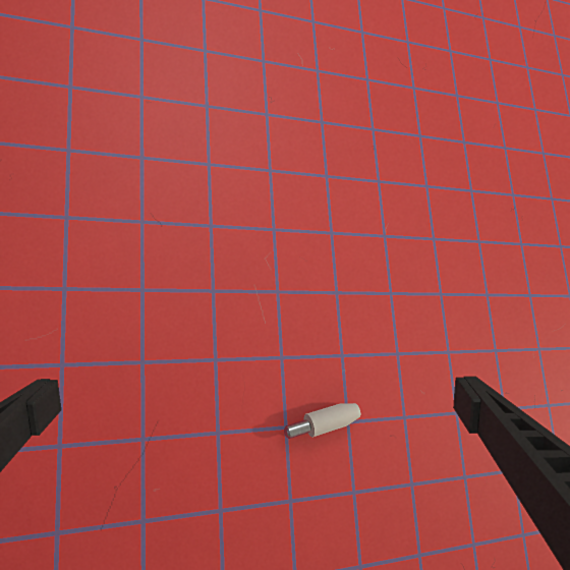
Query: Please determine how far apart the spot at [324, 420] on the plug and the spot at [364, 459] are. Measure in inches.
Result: roughly 1.2 in
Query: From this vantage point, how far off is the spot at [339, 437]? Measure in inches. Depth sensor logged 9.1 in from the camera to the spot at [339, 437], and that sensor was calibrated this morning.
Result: 9.1 in
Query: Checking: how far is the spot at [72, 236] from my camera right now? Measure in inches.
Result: roughly 8.3 in
